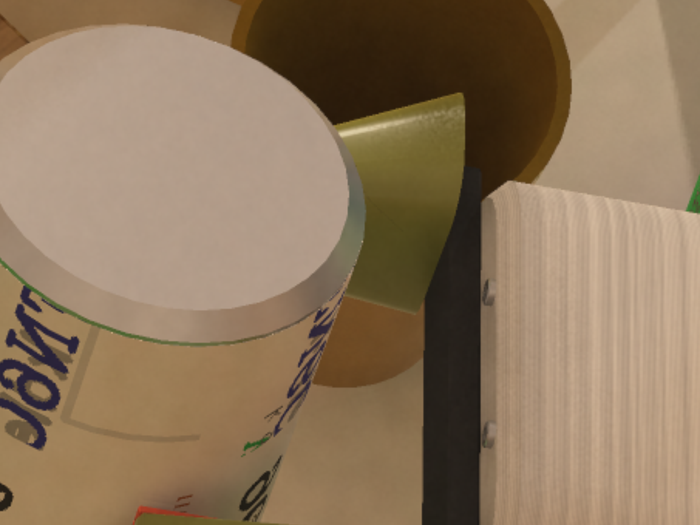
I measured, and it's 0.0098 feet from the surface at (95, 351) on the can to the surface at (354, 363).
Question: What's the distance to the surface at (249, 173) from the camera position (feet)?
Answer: 5 feet

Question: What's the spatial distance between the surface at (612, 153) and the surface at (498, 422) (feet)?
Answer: 1.1 feet

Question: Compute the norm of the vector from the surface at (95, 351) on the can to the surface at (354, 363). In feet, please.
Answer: Roughly 1.1 feet. The 0.0098 feet figure must have the wrong number or unit.

